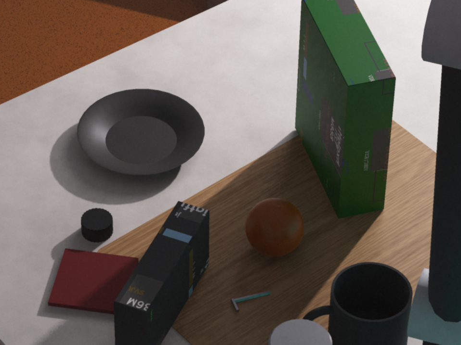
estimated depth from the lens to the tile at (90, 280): 2.34 meters
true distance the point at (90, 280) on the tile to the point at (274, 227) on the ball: 0.21 meters
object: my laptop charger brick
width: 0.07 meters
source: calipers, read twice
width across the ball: 0.07 meters
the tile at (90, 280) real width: 0.08 meters
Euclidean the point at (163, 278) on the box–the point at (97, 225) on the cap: 0.18 meters
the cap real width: 0.04 meters
